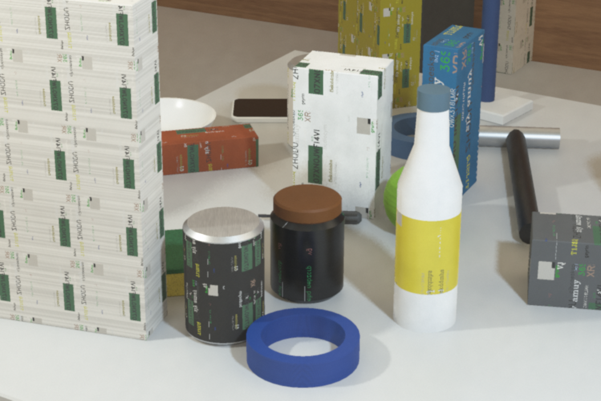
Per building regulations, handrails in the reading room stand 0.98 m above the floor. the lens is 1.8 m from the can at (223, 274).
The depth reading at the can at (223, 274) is 1.8 m.
